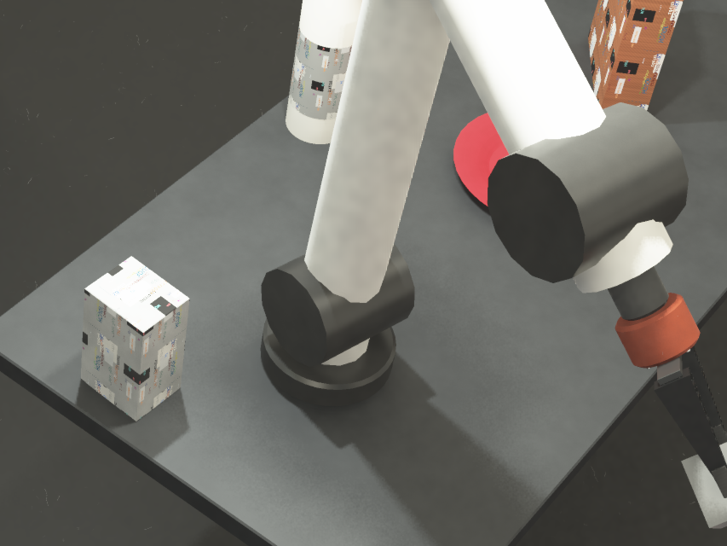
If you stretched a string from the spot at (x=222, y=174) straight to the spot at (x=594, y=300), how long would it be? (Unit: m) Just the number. 0.46
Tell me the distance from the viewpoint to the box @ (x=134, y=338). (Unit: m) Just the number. 1.78
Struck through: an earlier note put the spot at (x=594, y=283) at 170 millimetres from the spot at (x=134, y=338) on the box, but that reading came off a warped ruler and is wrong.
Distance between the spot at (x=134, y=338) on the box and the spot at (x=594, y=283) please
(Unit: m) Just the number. 0.53
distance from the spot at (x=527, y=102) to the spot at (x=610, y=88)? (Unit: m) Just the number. 0.85
